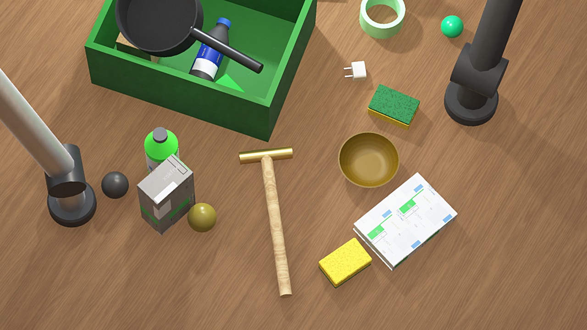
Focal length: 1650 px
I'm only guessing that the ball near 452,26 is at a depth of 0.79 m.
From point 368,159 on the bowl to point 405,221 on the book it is 0.17 m.
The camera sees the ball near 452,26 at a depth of 3.53 m.
